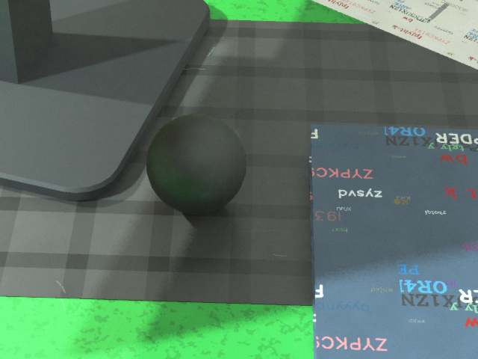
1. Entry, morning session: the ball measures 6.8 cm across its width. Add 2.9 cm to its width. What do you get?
It works out to 9.7 cm.
